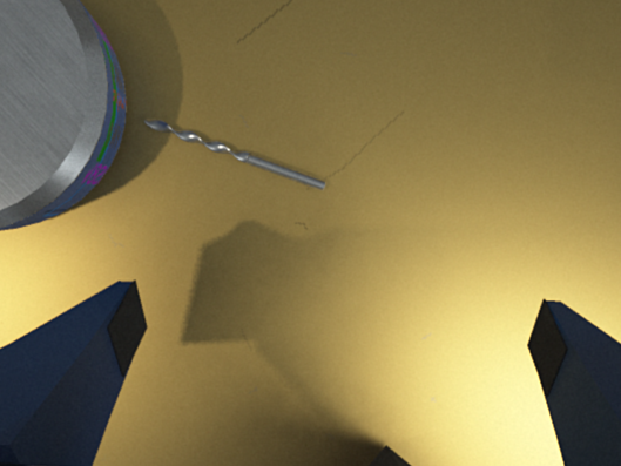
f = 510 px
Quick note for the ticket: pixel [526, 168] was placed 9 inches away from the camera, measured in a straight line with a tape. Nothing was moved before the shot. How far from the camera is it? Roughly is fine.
9 inches
